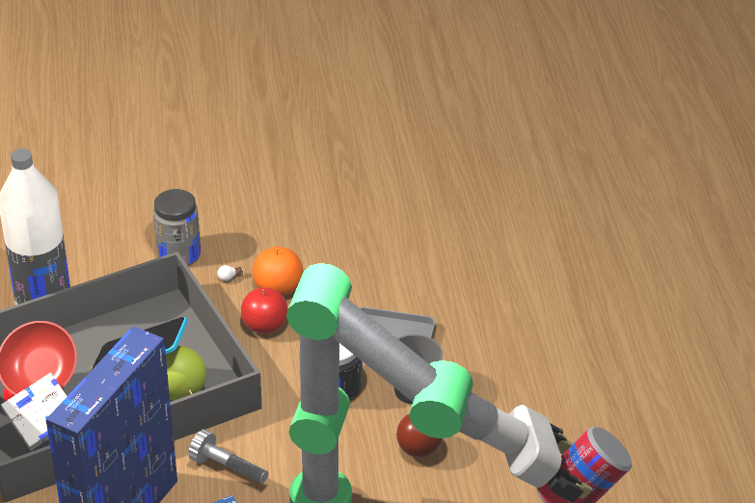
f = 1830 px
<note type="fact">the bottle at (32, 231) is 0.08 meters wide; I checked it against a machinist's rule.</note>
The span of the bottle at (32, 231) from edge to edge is 0.08 meters.
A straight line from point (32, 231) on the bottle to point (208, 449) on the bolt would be 0.4 meters long.
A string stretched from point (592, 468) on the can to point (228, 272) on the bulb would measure 0.74 meters.
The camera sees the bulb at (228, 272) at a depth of 2.72 meters.
